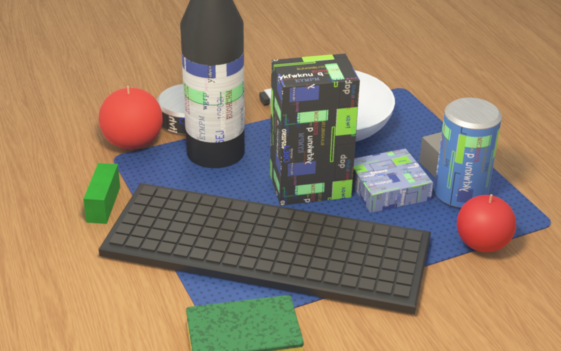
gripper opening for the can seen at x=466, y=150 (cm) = 6.5
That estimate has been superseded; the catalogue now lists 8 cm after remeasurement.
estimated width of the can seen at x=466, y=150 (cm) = 8
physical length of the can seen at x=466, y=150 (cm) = 16.4
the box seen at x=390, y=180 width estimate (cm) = 11
